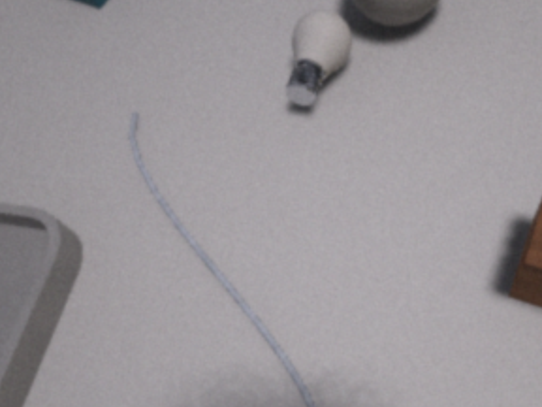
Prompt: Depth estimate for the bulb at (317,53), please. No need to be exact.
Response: 0.28 m

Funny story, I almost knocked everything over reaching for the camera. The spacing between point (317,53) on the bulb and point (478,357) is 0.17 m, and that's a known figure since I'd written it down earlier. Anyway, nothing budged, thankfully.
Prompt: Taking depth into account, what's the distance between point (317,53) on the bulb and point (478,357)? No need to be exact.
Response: 0.17 m

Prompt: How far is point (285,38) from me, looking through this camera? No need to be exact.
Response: 0.33 m

